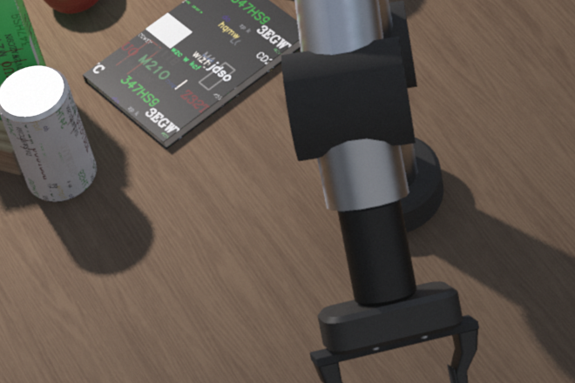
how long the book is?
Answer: 0.6 ft
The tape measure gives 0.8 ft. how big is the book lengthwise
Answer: 0.8 ft
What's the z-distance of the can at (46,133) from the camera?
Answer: 8.2 ft
